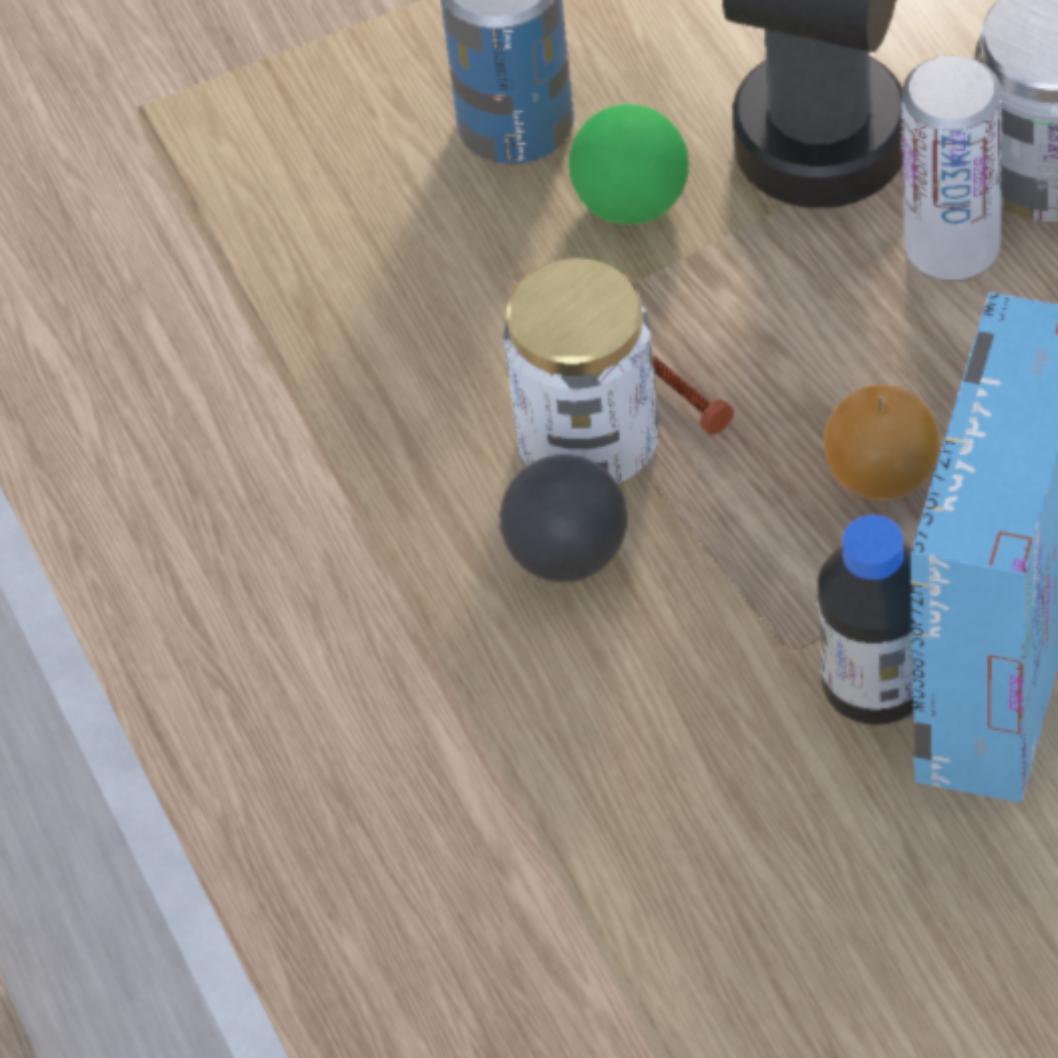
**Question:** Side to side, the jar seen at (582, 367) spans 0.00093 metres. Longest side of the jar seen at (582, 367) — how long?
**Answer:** about 0.1 metres

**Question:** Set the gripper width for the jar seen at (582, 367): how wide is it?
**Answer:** About 0.07 metres, going by the photo. Is 0.00093 metres a typo?

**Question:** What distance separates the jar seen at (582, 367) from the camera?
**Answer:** about 2.41 metres

